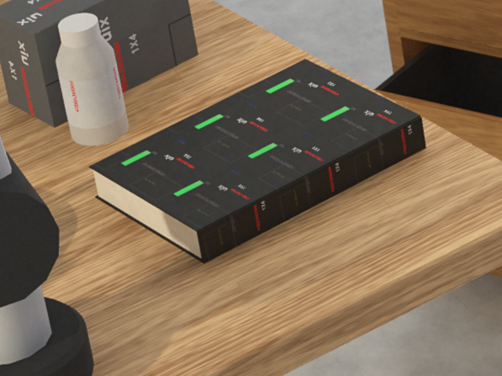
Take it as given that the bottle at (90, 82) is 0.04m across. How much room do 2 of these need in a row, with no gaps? Going by the figure you gave, it's 0.08m.
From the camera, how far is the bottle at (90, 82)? It's 2.02m away.
